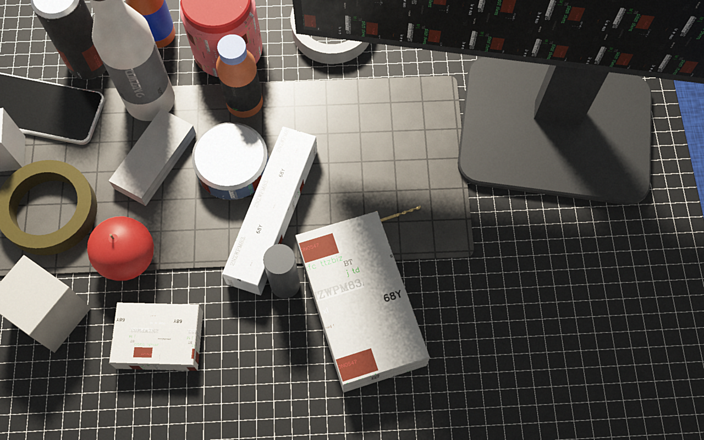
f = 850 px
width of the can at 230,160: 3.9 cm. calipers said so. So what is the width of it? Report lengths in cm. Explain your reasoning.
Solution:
Real span ≈ 3.9 cm, as given
There's nothing to calculate: the width is 3.9 cm.
